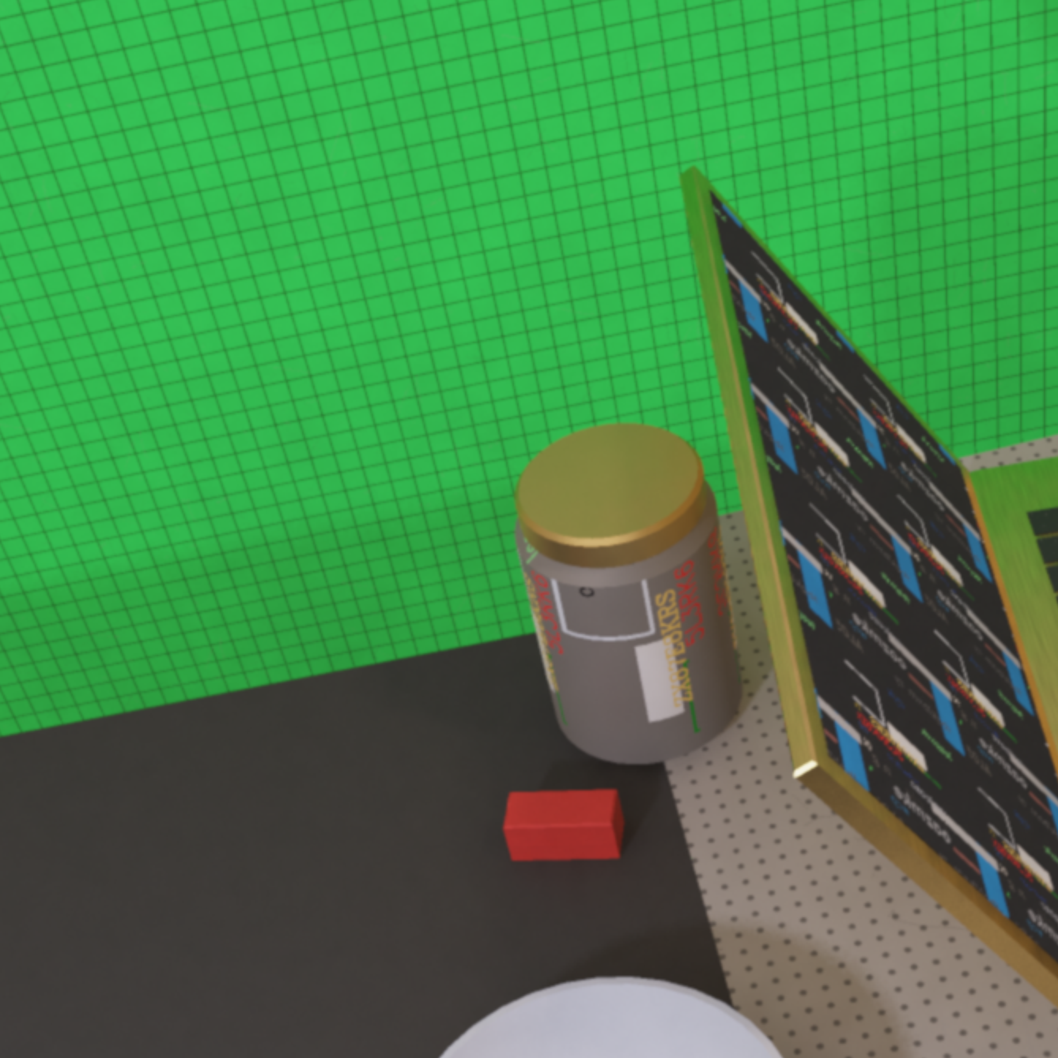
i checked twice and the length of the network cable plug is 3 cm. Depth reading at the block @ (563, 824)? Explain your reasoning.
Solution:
Physical span: about 4.7 cm
Opposite edges: (505, 826), (622, 823)
Span in the image = sqrt((622 - 505)^2 + (826 - 823)^2) = 117 px
Focal length: about 2080 px
Depth = focal length * physical span / span in the image = 2080 * 4.7 / 117 = 83.6 cm
